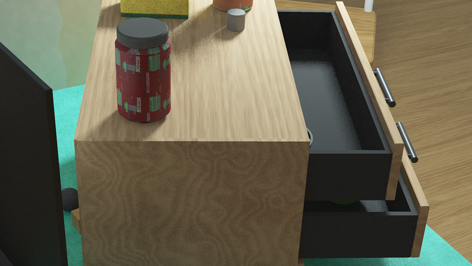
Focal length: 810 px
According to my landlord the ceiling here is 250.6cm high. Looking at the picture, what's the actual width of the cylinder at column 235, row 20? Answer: roughly 2.7cm
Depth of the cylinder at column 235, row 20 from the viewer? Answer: roughly 124.3cm
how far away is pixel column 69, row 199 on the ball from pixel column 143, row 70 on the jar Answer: roughly 42.4cm
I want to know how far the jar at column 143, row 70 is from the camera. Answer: roughly 96.8cm
